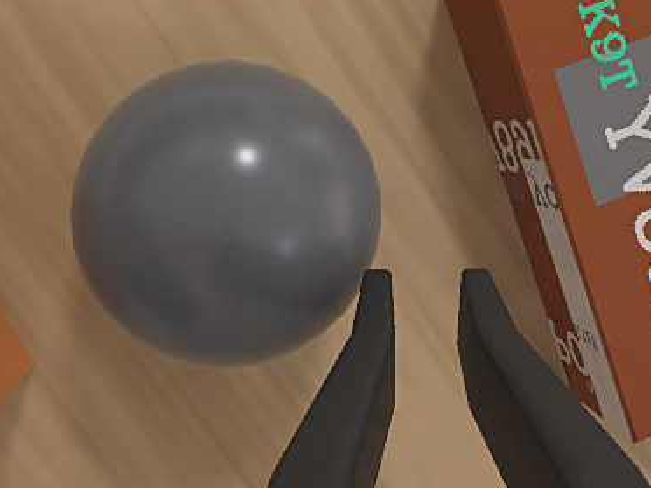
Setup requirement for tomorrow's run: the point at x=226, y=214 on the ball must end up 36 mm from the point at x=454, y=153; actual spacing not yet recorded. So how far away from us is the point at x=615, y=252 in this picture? 144 mm, roughly.
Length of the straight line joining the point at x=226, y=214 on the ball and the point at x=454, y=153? They're about 77 mm apart.
